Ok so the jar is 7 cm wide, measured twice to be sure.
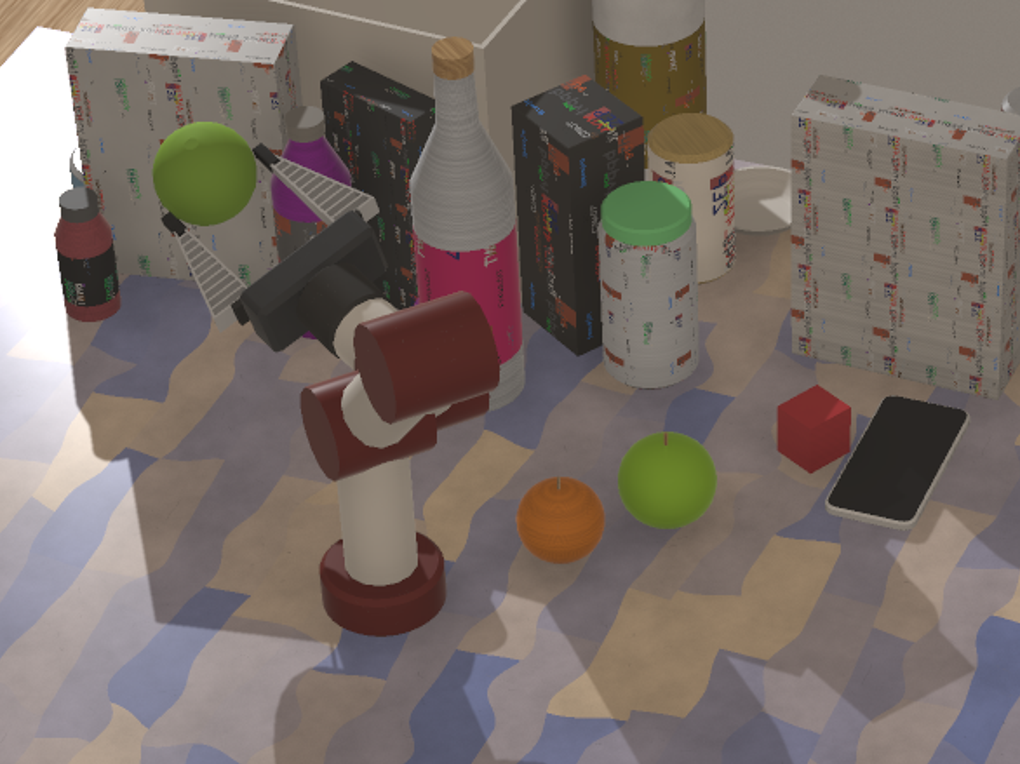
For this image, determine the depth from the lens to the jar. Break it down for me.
Actual size = 7.0 cm (as stated)
Edge pixels: (601, 286), (697, 284)
Size in the image = sqrt((697 - 601)**2 + (286 - 284)**2) = 96 px
Focal length ~ 3970 px
Distance = focal length * actual size / size in the image = 3970 * 7.0 / 96 = 289.5 cm
